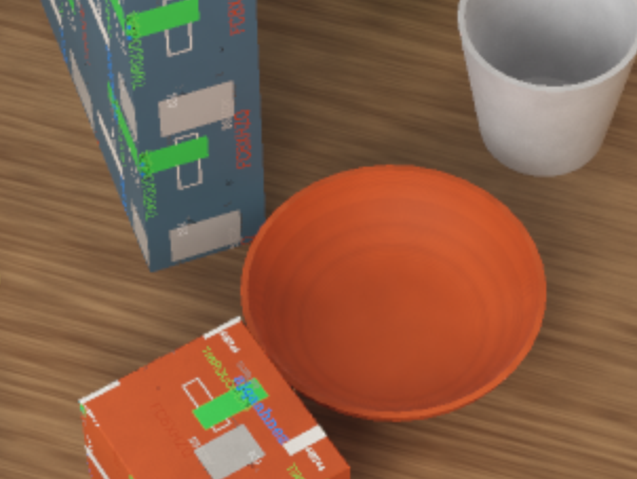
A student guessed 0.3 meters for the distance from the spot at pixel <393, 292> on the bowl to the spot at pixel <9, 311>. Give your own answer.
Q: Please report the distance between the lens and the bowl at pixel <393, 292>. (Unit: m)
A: The bowl at pixel <393, 292> is at a depth of 1.4 meters.
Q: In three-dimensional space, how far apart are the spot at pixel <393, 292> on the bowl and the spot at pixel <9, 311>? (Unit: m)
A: The straight-line distance between the spot at pixel <393, 292> on the bowl and the spot at pixel <9, 311> is 0.2 meters.
